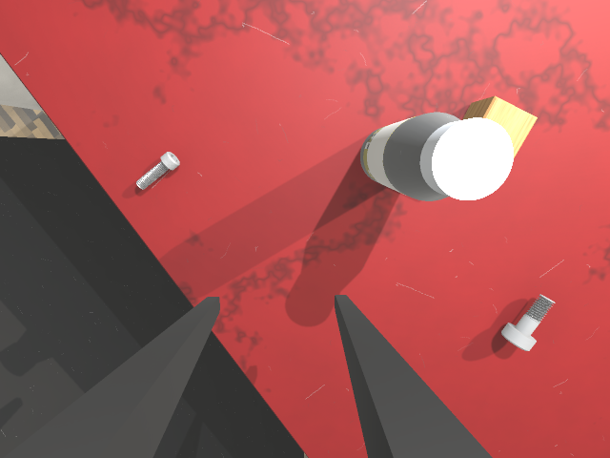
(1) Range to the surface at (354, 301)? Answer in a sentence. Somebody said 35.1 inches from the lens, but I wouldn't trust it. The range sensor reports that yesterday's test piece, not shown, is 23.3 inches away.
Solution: The camera is 10.7 inches from the surface at (354, 301).
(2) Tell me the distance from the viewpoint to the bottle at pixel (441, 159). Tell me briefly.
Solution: Estimated at 4.7 inches.
